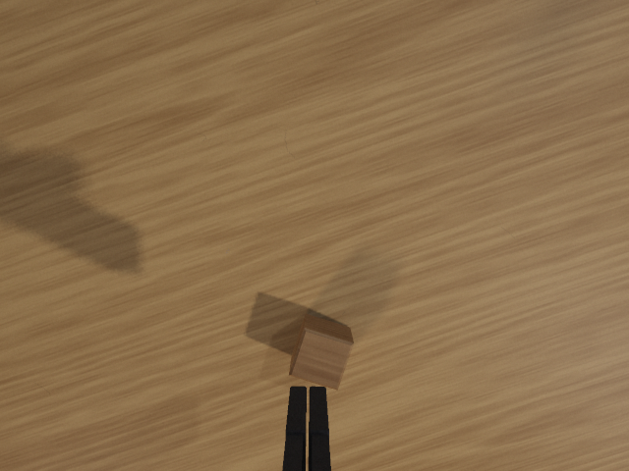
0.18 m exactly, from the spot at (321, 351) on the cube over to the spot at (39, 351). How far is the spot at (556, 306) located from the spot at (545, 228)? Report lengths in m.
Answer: 0.05
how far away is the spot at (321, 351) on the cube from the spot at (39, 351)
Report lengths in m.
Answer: 0.18
